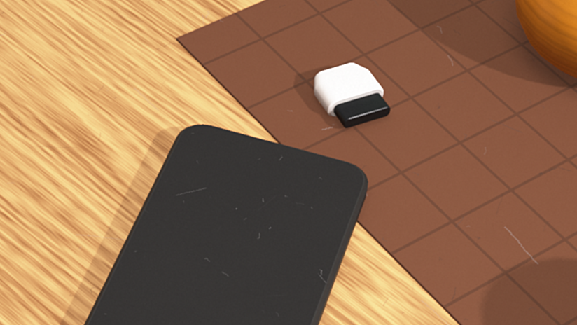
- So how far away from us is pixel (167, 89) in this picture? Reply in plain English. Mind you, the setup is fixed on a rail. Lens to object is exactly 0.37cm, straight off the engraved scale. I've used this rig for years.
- That 0.37cm doesn't fit this picture. I'd estimate 69.9cm.
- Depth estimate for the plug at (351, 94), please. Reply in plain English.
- Somewhere near 69cm.
